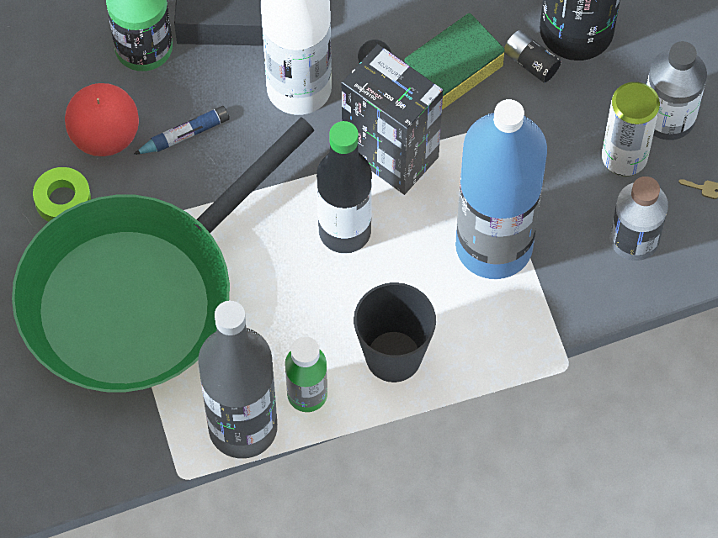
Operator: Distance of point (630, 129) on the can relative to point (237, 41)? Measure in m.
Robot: roughly 0.49 m
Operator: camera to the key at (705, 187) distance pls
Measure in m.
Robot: Around 2.84 m.
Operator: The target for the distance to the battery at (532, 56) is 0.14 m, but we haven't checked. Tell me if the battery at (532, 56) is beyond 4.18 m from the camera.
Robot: no
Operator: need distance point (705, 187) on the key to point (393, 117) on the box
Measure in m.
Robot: 0.39 m or so.
